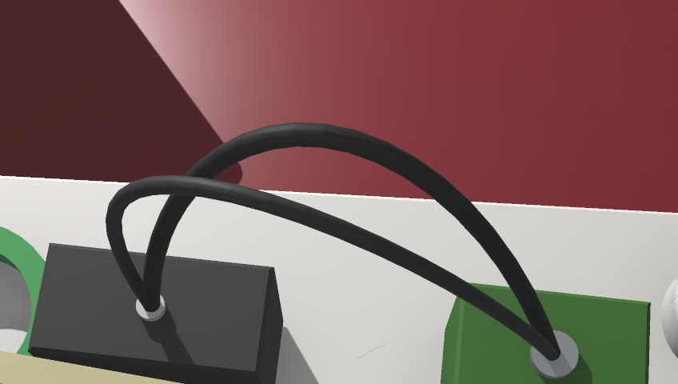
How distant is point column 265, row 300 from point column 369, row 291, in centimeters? 12.2cm
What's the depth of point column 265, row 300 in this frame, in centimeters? 55.7cm
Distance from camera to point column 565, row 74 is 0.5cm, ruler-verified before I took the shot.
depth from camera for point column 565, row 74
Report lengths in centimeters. About 148.6cm, going by the photo. Is 0.5cm a typo?
